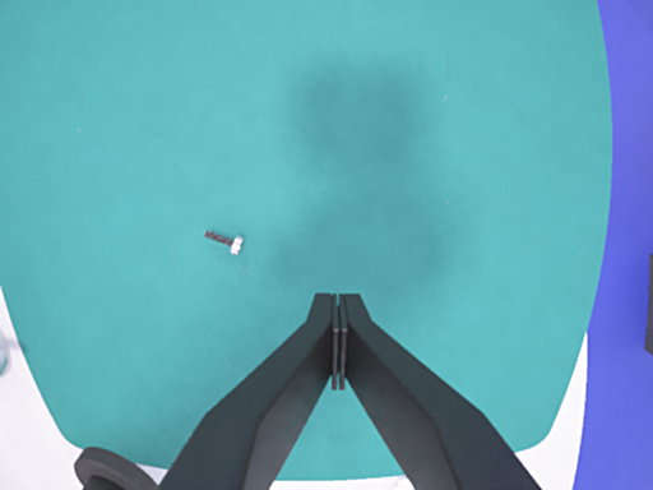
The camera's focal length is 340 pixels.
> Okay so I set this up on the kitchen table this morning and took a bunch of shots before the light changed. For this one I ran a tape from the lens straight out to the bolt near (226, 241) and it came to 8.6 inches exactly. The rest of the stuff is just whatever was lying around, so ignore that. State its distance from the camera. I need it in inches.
8.6
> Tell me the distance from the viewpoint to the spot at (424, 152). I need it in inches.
8.4
